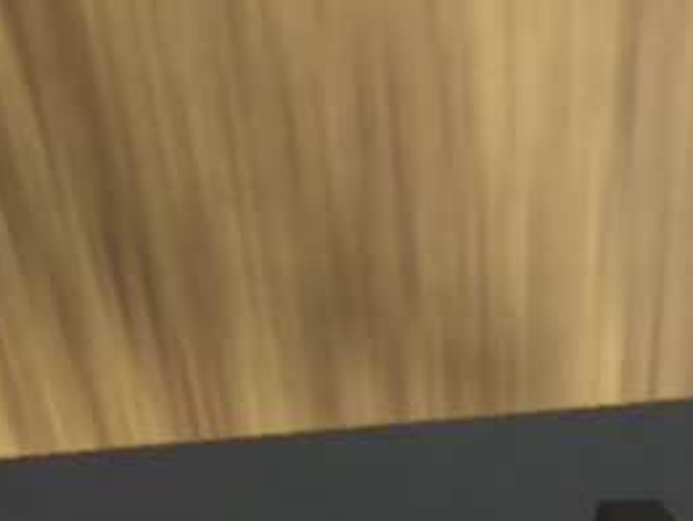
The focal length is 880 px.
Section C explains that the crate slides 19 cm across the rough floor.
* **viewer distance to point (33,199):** 13 cm.
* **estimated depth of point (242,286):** 14 cm.
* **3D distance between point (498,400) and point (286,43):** 7 cm.
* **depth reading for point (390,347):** 15 cm.
